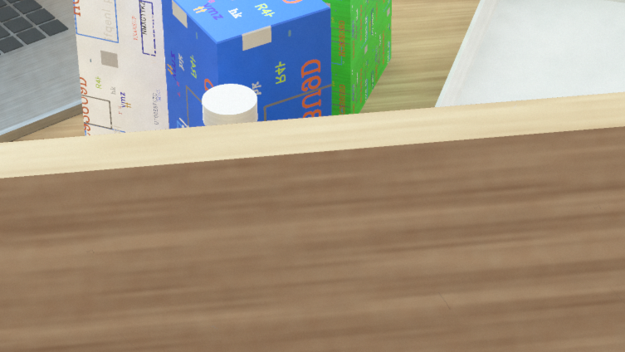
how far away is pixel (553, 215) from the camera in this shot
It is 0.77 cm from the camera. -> That 0.77 cm doesn't fit this picture. I'd estimate 0.77 meters.
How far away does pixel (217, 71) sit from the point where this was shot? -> 1.287 meters
